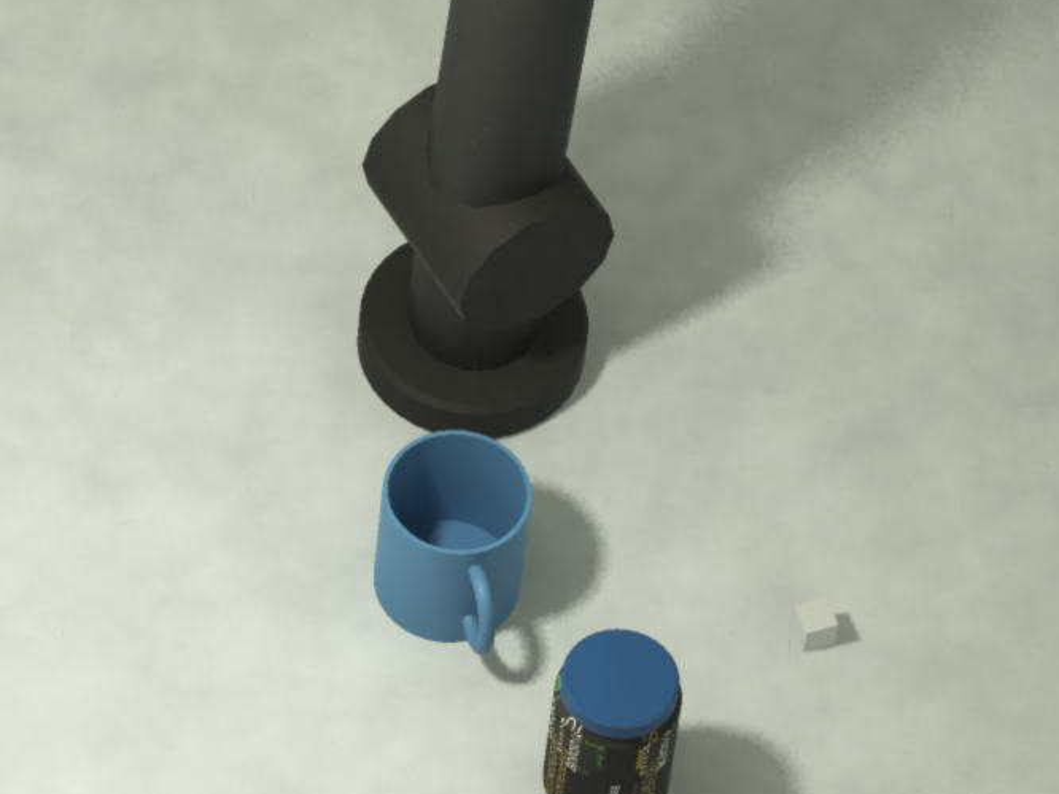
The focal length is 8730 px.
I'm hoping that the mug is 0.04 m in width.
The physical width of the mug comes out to 0.09 m.
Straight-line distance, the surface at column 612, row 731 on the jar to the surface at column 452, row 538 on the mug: 0.25 m.
